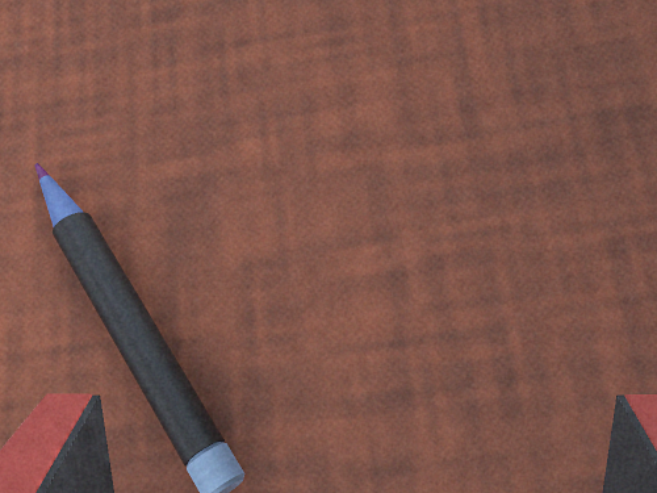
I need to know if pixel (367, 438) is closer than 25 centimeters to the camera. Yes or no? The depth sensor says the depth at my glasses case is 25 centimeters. yes
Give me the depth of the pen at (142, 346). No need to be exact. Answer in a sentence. Along the camera's viewing axis, the pen at (142, 346) is 19 centimeters out.
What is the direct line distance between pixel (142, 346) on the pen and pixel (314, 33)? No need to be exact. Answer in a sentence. As the crow flies, pixel (142, 346) on the pen to pixel (314, 33) is 10 centimeters.
